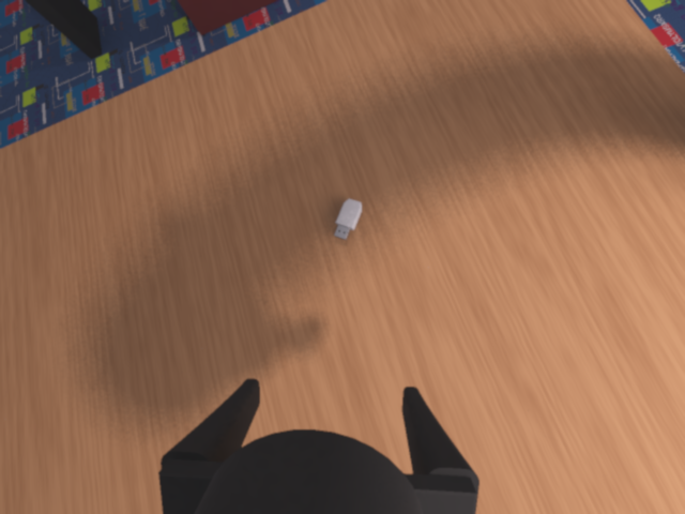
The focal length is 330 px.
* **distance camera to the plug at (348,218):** 312 millimeters
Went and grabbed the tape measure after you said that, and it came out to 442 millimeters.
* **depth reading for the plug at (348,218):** 442 millimeters
